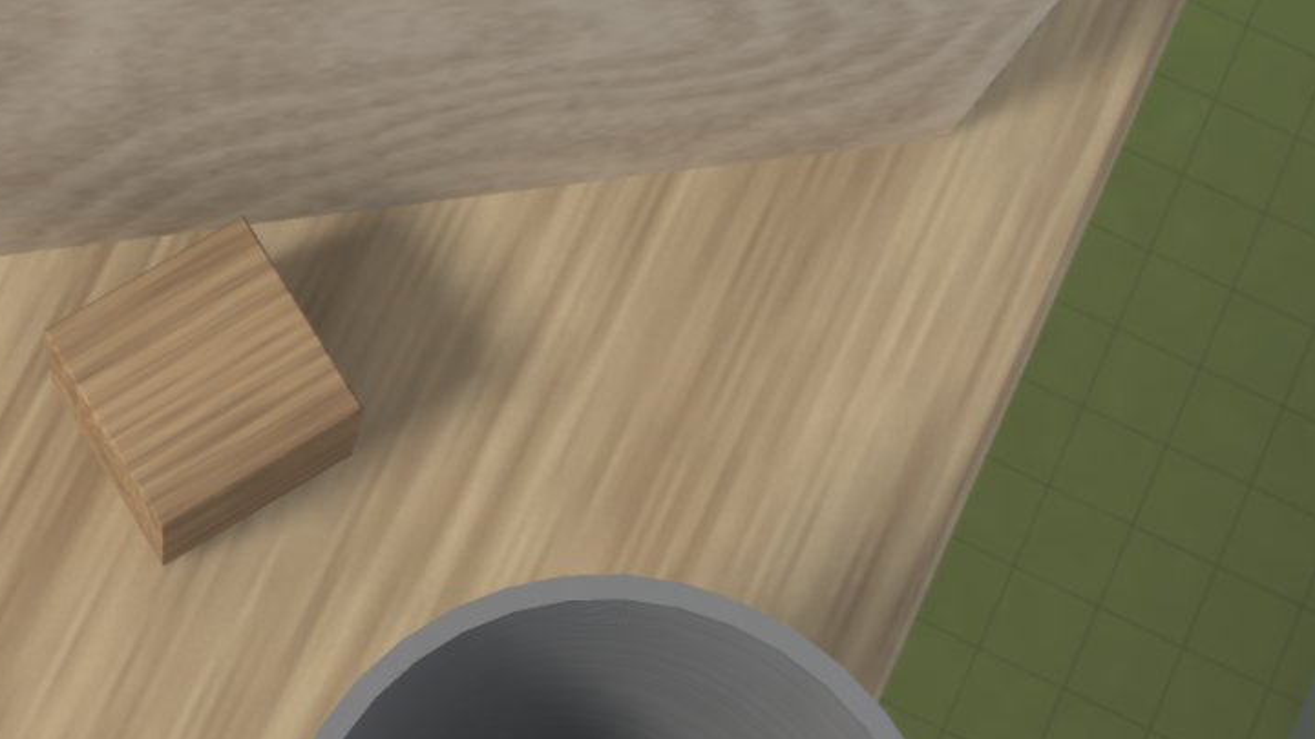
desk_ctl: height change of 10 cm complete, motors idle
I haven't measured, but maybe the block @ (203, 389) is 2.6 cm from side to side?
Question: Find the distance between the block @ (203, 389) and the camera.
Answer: 42.8 cm.

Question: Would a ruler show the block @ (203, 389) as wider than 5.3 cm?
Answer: No.

